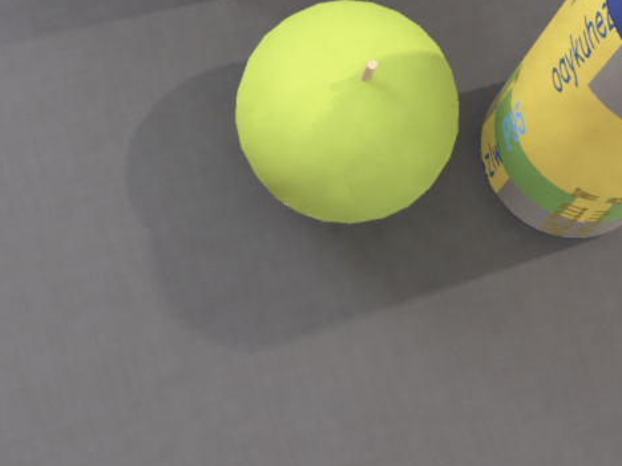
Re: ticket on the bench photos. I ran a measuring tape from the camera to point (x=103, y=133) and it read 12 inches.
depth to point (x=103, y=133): 12 inches
